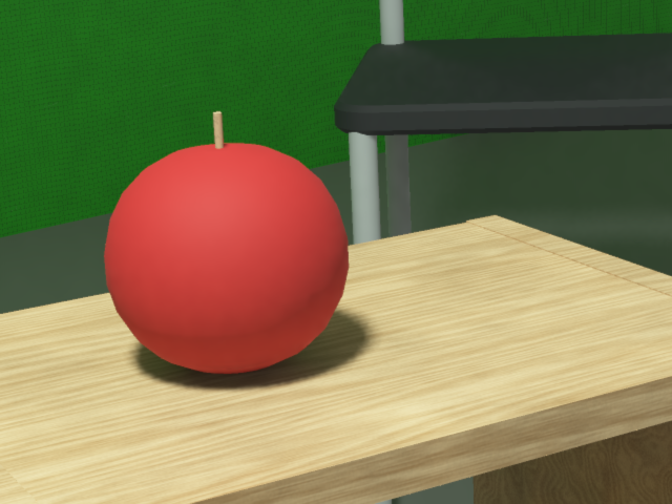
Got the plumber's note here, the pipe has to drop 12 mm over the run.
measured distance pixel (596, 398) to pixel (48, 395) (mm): 156
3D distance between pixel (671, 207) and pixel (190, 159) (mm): 2601
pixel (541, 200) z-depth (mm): 3087
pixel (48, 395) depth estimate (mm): 478
